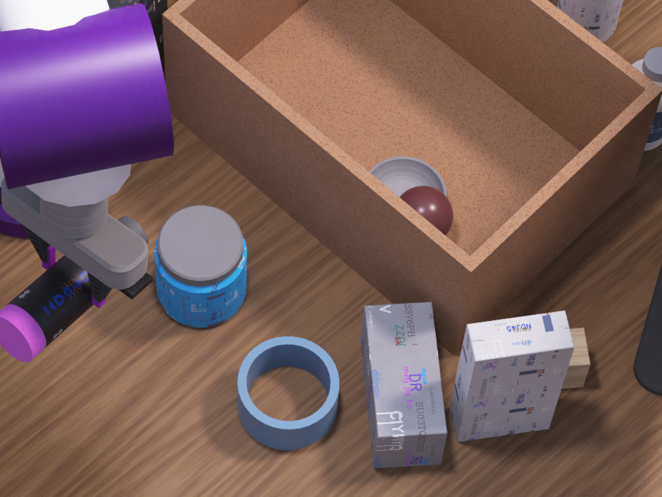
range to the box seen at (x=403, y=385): 200 cm
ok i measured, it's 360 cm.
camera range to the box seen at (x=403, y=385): 360 cm
